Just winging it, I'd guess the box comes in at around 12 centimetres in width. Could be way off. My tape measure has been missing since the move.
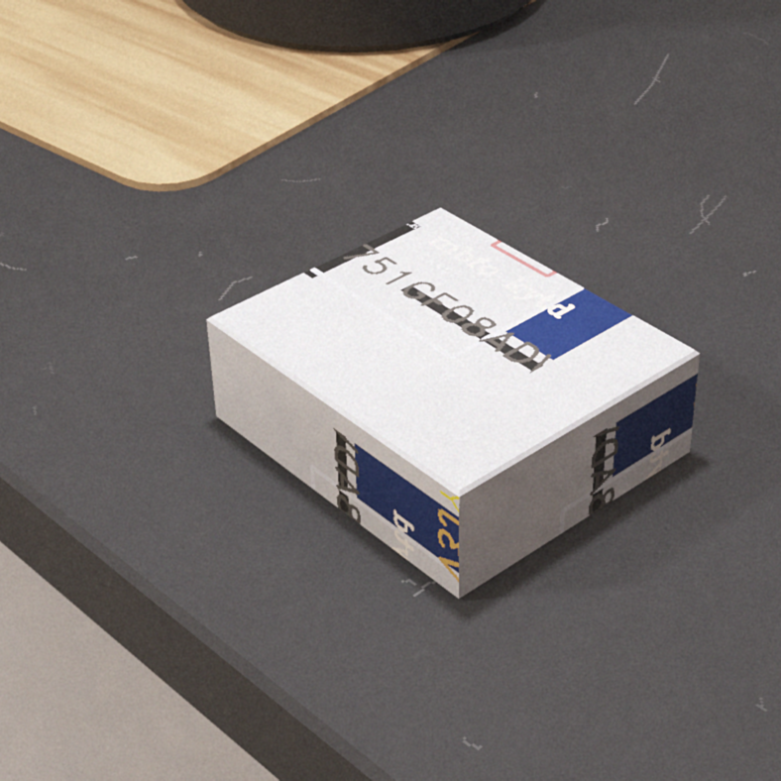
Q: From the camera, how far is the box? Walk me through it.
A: True span ~ 8.7 cm
Edge pixels: (308, 271), (612, 500)
Span in the image = sqrt((612 - 308)**2 + (500 - 271)**2) = 381 px
Focal length ~ 1750 px
Depth = focal length * true span / span in the image = 1750 * 8.7 / 381 = 40.0 cm
